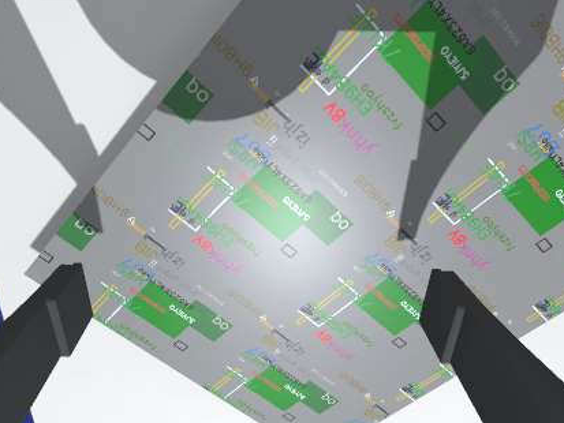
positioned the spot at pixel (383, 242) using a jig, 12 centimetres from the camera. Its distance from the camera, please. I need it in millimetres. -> 120
